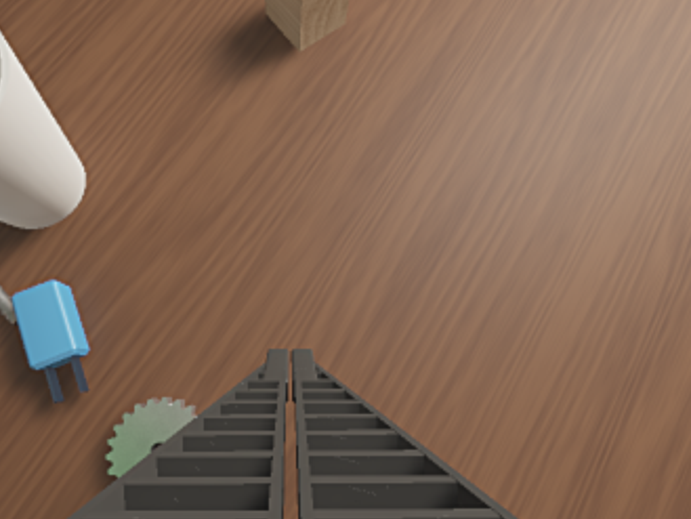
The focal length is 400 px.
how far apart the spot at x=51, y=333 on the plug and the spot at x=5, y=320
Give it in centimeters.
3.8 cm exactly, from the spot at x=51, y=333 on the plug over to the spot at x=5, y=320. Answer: 3.8
